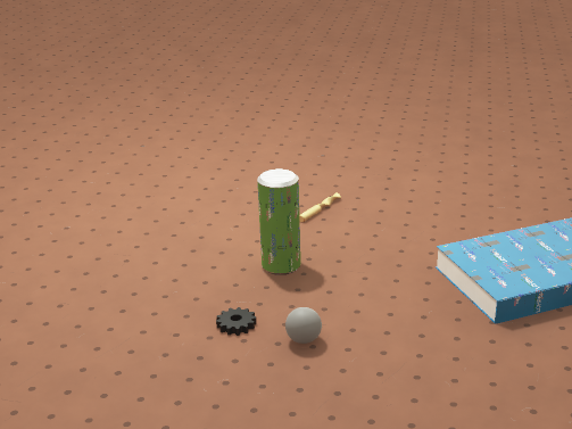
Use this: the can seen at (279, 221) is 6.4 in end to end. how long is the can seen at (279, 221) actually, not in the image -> 6.4 in
